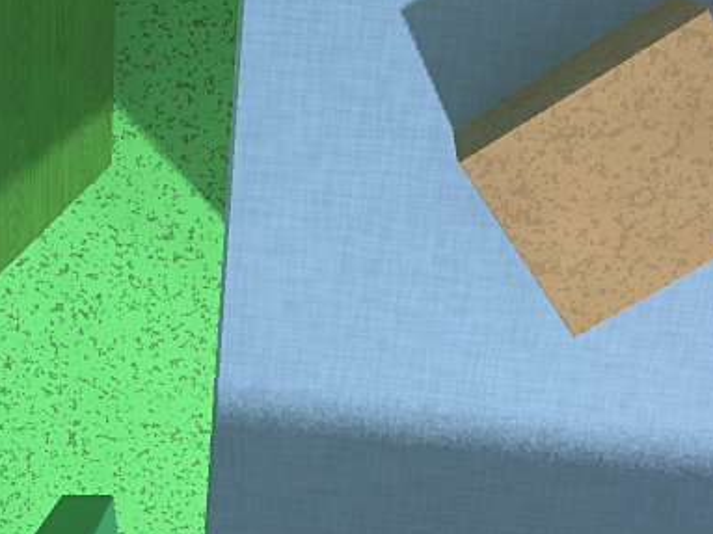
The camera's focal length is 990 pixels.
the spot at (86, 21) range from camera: 0.844 m
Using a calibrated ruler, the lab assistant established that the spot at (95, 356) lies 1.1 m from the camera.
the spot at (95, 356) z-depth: 1.1 m
